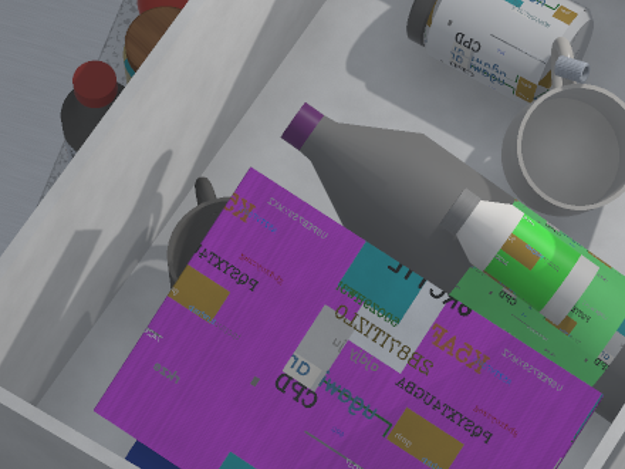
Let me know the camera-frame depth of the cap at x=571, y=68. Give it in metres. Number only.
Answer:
2.15
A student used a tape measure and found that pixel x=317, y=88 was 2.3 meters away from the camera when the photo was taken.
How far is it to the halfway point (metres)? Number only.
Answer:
1.15
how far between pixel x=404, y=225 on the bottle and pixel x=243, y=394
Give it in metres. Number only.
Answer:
0.17
